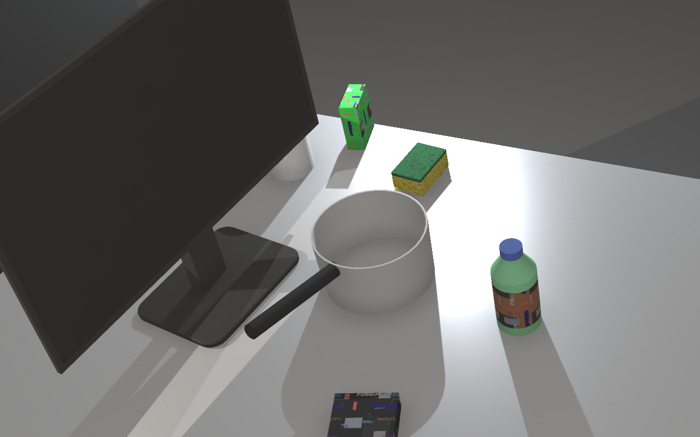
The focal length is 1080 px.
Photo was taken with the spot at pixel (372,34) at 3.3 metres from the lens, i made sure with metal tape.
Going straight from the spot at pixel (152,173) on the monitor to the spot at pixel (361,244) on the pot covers 0.4 metres.
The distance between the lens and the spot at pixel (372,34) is 3.3 metres.
